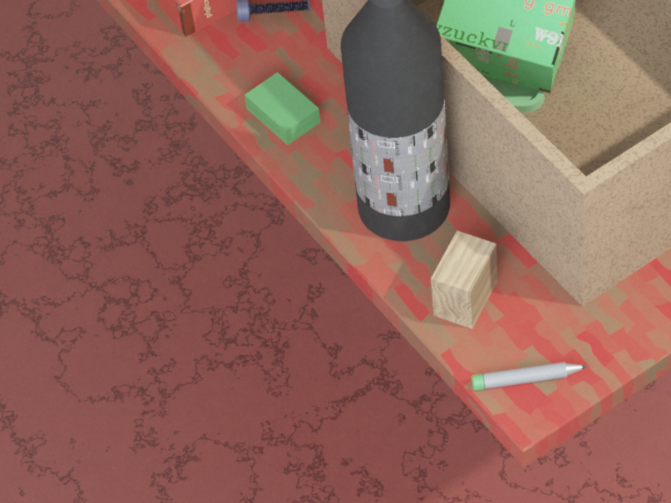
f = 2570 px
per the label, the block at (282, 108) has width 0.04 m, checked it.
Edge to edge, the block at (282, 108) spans 0.04 m.
